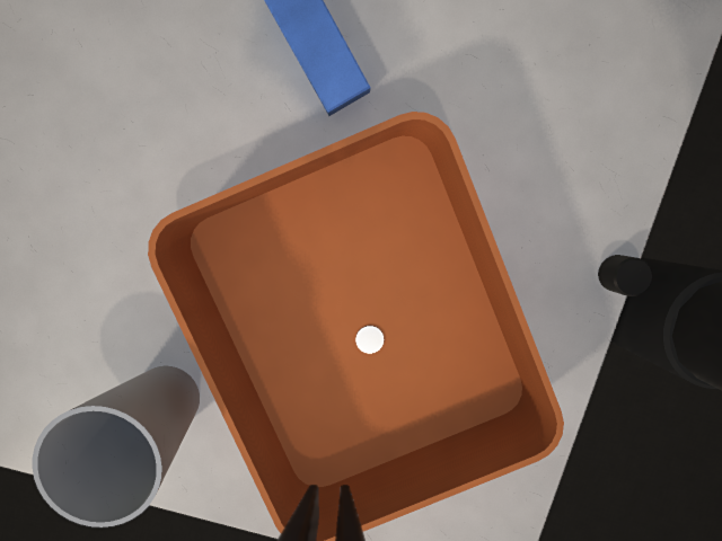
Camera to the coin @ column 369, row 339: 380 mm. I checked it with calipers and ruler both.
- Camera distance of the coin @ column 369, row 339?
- 380 mm
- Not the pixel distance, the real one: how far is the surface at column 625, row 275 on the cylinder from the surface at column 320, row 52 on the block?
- 268 mm
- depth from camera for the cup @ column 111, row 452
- 339 mm
